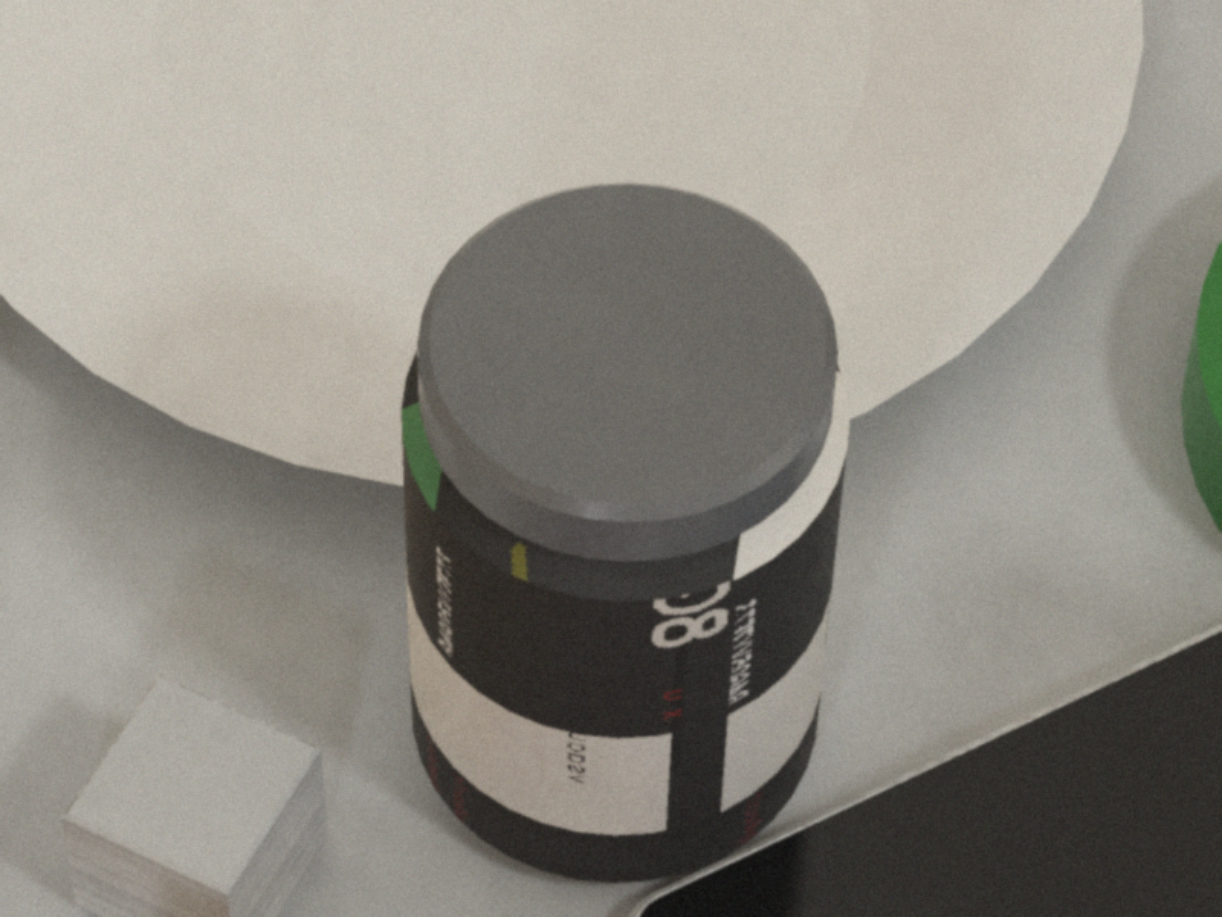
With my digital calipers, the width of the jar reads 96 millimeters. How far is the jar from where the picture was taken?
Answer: 937 millimeters
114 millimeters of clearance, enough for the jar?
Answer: yes
